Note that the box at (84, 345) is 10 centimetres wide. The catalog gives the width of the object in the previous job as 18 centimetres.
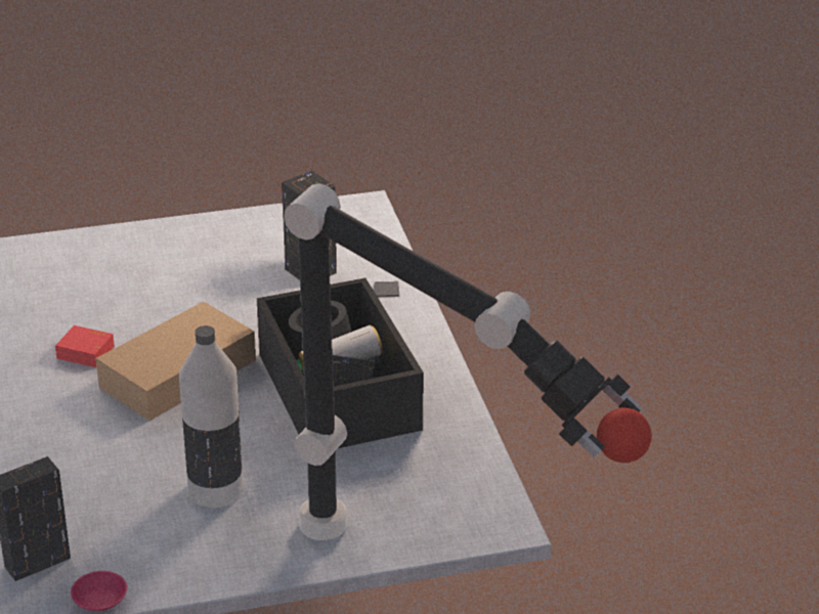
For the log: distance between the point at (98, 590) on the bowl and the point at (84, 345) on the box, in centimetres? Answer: 71 centimetres.
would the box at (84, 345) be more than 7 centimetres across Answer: Yep.
